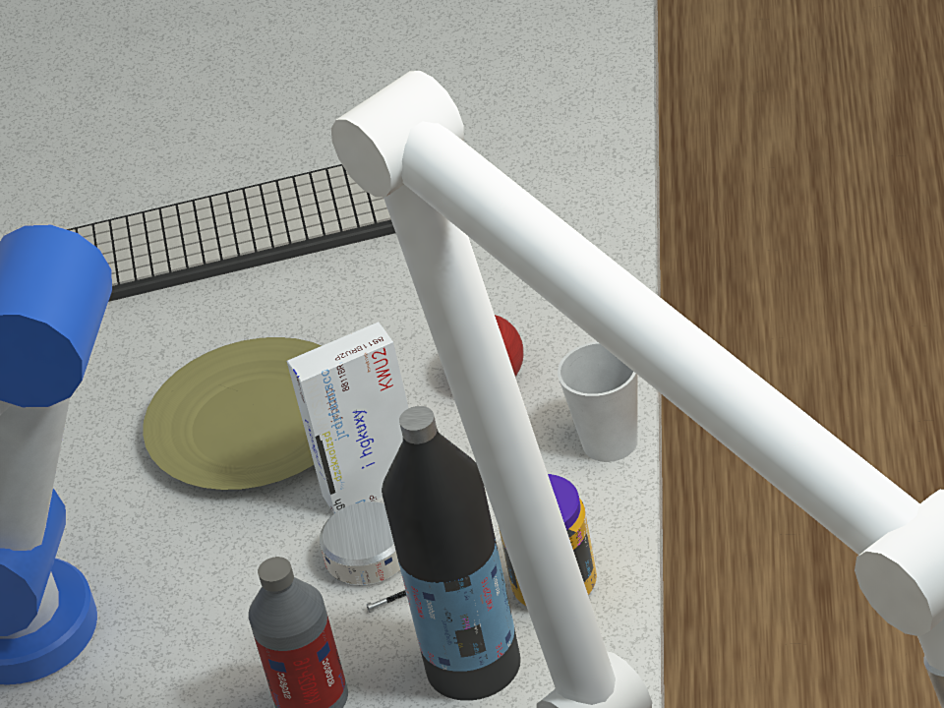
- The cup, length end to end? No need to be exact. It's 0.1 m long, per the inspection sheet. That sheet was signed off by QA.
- 0.1 m
